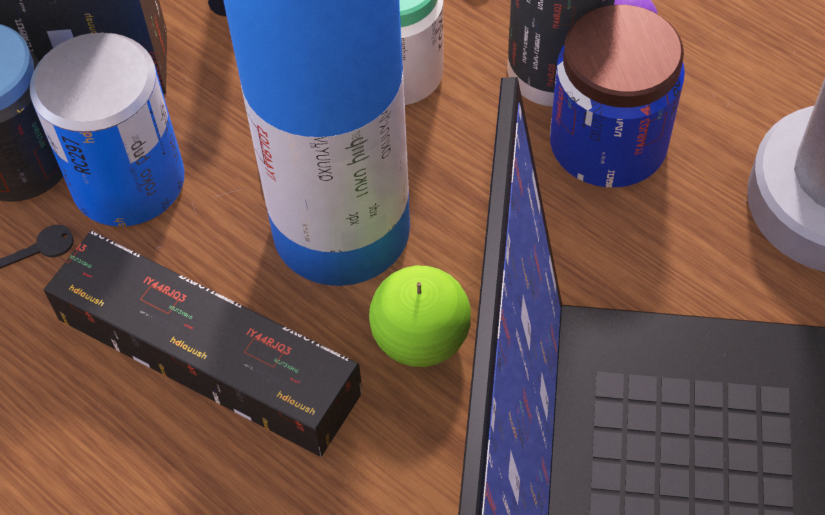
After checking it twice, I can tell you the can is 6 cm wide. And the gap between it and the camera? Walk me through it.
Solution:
Physical size = 6.0 cm (from the question)
Edge pixels: (53, 152), (166, 107)
Size in the image = sqrt((166 - 53)^2 + (152 - 107)^2) = 122 px
Focal length: about 1360 px
Depth = focal length * physical size / size in the image = 1360 * 6.0 / 122 = 66.9 cm
